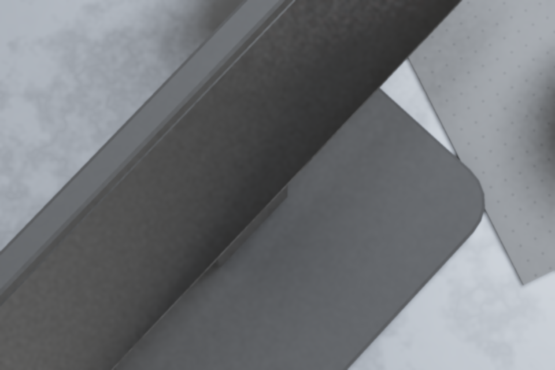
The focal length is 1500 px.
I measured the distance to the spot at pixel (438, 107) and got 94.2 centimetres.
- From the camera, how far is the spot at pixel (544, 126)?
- About 94 centimetres
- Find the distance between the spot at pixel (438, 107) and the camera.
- 94.2 centimetres
